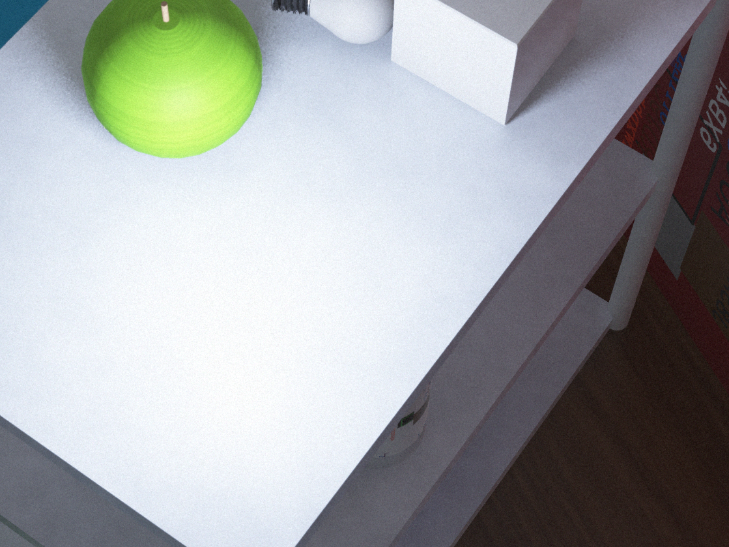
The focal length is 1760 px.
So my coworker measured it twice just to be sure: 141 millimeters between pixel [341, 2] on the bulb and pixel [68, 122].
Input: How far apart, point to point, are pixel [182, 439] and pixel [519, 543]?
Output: 438 millimeters
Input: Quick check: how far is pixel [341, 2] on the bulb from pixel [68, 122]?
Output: 141 millimeters
